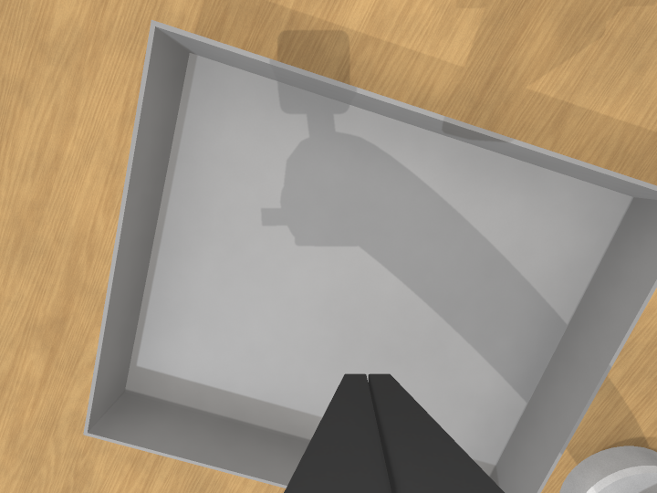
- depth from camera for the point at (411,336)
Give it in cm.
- 23.7 centimeters
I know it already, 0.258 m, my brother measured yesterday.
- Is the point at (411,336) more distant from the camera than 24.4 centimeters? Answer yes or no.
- yes
